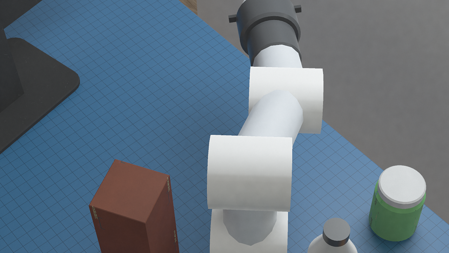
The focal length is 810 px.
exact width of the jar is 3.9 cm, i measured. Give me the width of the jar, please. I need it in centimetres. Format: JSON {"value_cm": 3.9}
